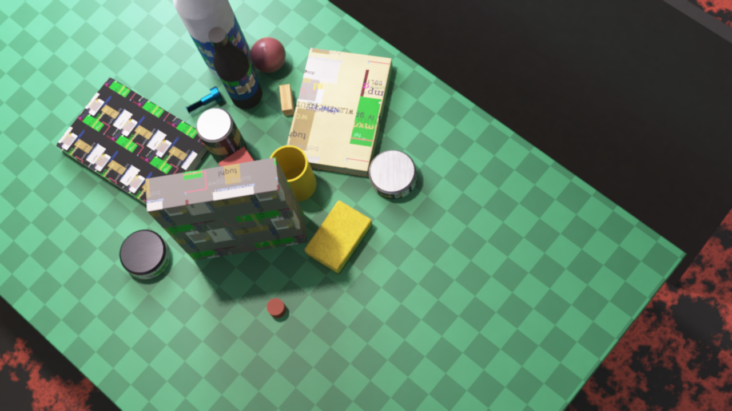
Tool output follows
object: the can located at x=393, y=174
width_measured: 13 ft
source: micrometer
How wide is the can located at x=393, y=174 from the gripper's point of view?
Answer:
I think there's been a mix-up: it looks like 0.3 ft, not 13 ft.
